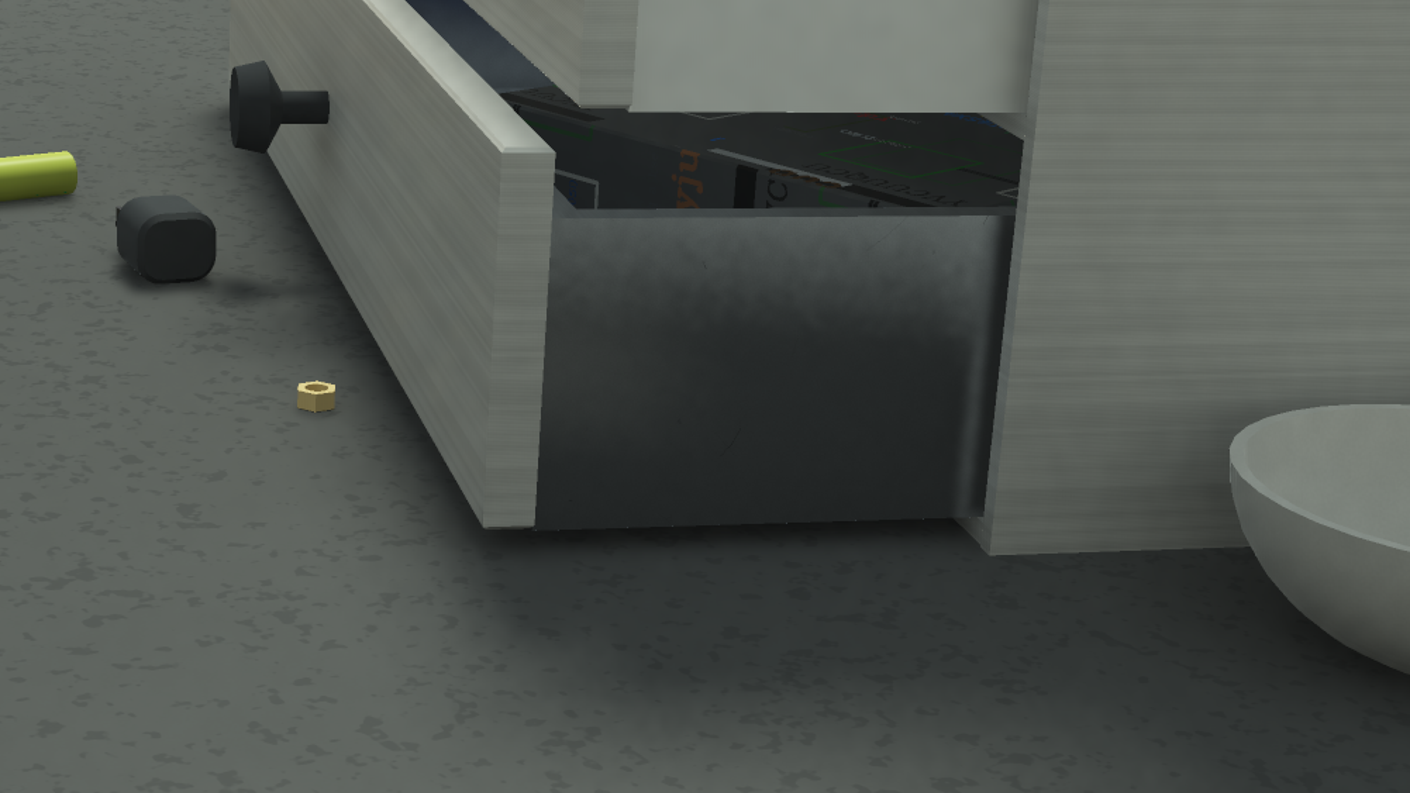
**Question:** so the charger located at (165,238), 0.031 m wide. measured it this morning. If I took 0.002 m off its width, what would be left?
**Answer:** 0.029 m.

